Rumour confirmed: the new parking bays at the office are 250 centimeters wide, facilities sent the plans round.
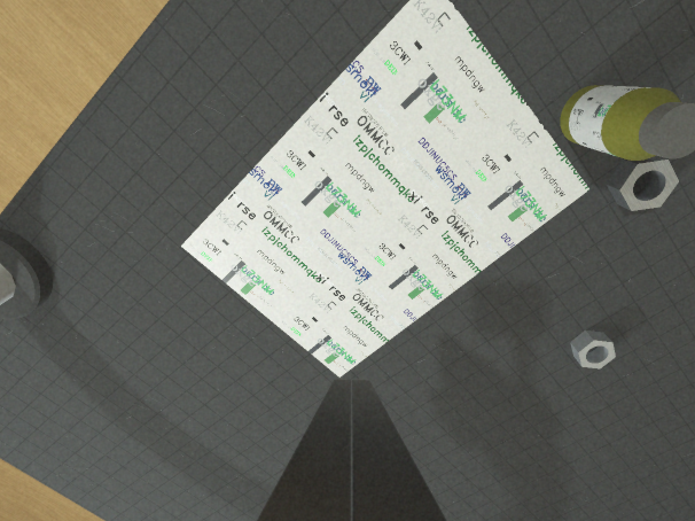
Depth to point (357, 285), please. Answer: roughly 38.8 centimeters
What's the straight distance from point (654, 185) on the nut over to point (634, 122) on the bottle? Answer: roughly 12 centimeters
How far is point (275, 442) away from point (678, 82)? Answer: roughly 51.3 centimeters
